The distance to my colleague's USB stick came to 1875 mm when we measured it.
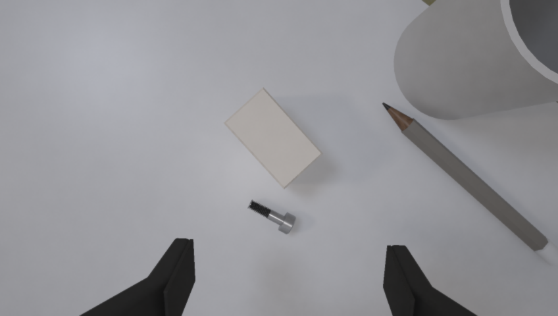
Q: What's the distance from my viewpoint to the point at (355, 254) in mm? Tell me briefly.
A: 247 mm.
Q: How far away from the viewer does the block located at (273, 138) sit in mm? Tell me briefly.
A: That's 205 mm.
